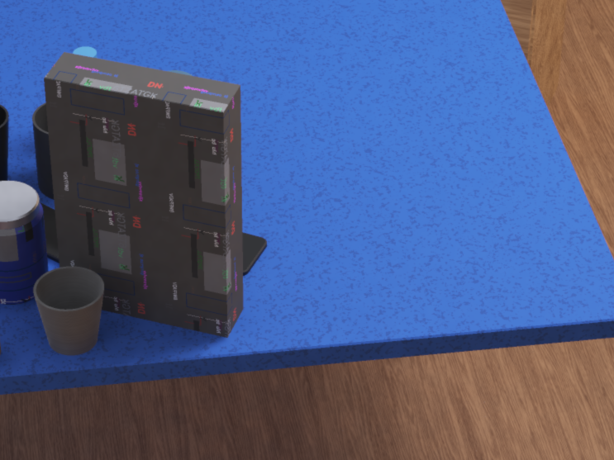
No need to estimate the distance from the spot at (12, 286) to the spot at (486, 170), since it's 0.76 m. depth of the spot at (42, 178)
3.01 m
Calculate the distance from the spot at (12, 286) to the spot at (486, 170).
0.76 m
